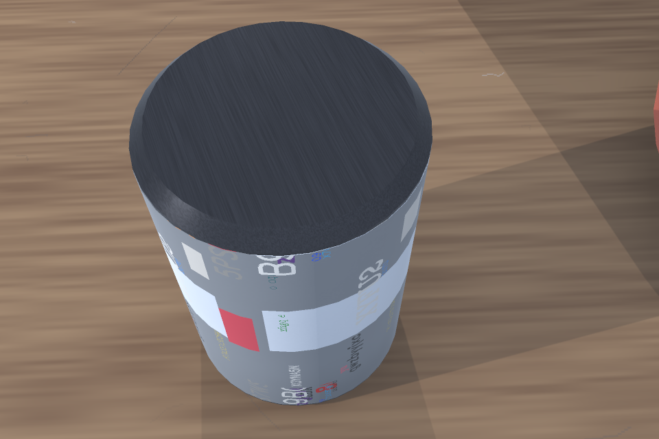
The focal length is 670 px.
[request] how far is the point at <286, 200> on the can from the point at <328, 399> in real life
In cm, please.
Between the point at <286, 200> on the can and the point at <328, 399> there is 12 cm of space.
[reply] 12 cm.
